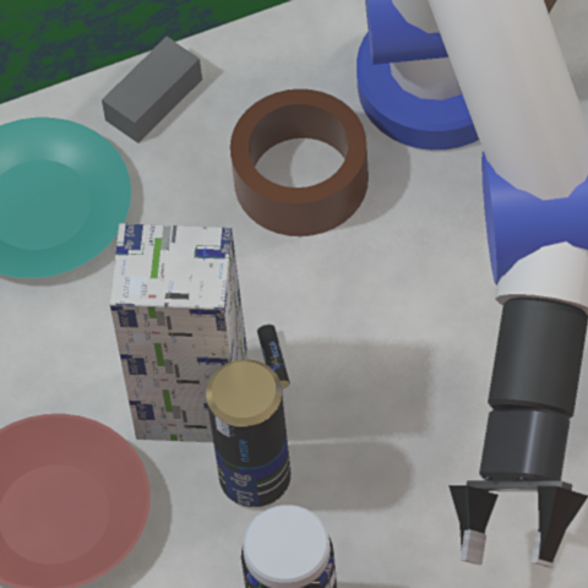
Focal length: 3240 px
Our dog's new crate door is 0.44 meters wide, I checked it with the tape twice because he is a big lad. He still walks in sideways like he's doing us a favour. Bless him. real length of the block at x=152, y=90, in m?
0.08 meters.
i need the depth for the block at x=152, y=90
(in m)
2.52 meters.
